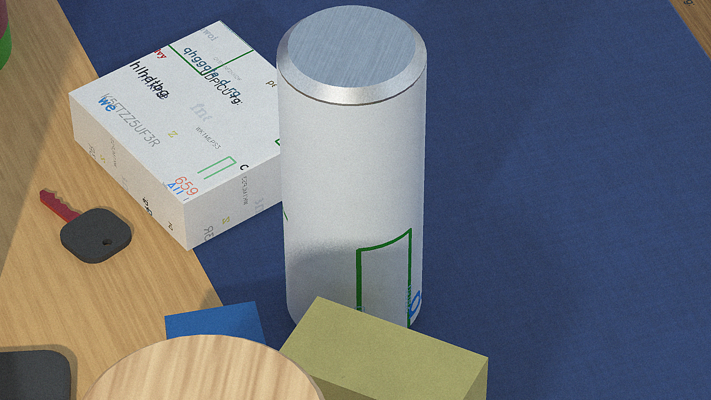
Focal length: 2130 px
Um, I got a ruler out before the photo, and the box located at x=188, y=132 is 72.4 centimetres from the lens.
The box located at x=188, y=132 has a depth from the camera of 72.4 centimetres.
